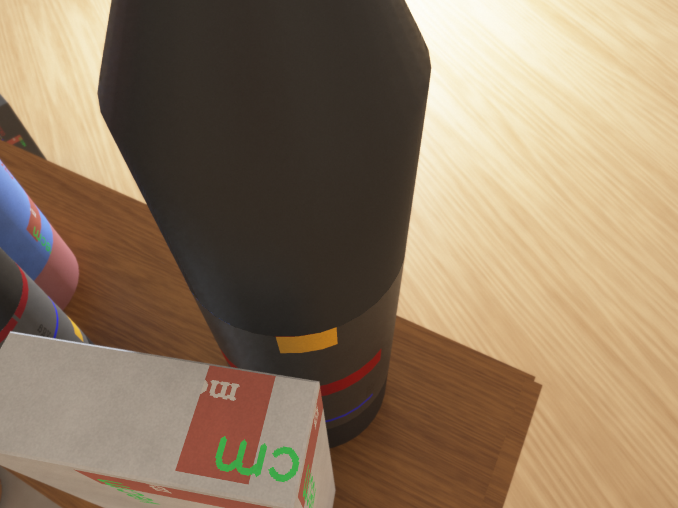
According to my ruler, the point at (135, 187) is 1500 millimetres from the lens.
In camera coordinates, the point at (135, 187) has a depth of 1500 millimetres.
